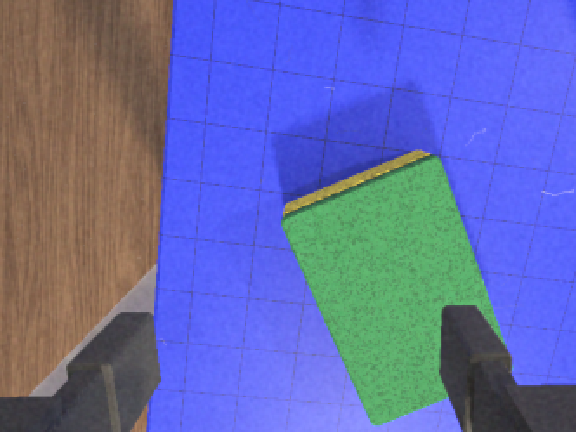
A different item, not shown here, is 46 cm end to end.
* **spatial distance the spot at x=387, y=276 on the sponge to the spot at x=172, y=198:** 10 cm.
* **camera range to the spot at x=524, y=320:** 21 cm.
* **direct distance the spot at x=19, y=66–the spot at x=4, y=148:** 19 cm.
